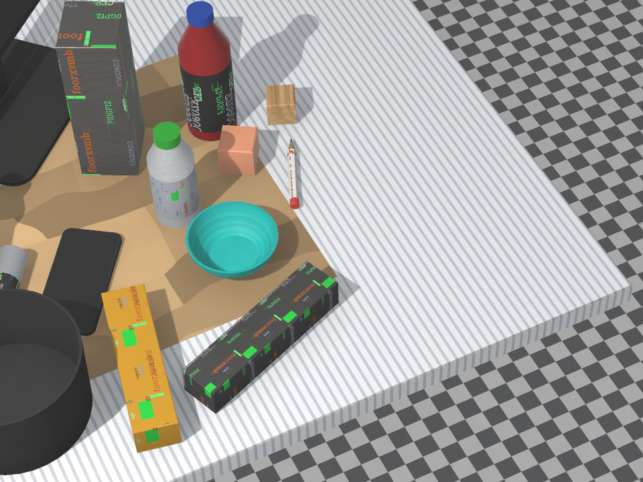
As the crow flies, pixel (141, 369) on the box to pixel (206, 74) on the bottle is 0.37 meters.
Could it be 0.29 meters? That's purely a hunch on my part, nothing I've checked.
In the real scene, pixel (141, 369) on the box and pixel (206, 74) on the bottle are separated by 0.37 meters, point to point.
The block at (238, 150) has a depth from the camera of 1.88 meters.
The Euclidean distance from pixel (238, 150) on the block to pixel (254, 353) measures 0.28 meters.
